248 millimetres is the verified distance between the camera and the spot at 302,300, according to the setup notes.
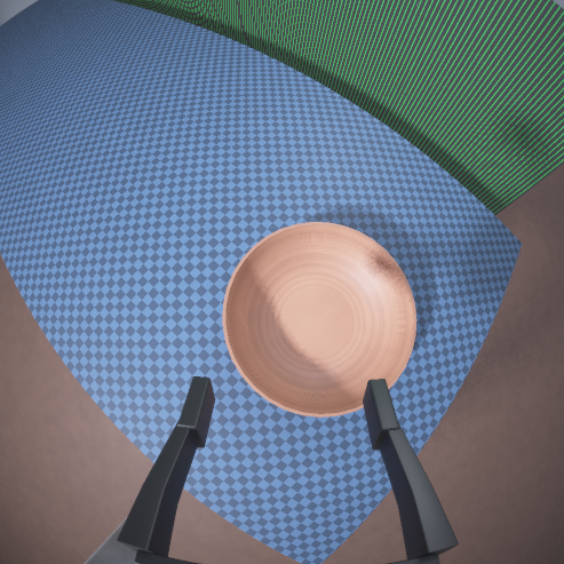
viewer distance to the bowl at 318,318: 245 millimetres
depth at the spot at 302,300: 248 millimetres
